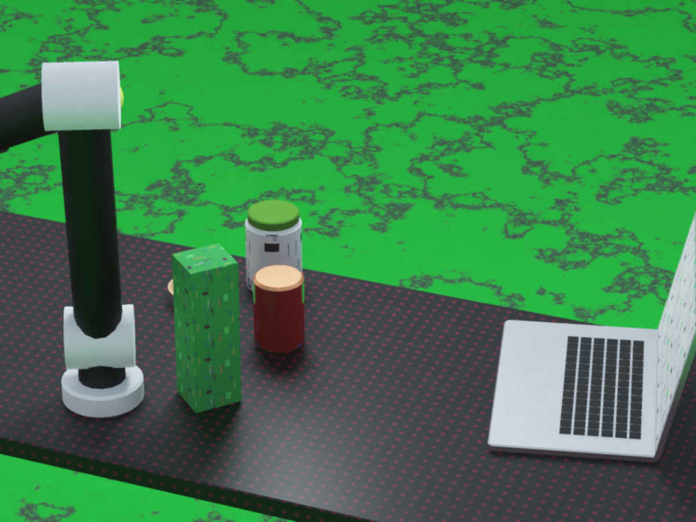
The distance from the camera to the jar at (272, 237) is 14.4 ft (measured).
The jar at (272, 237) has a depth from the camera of 14.4 ft.
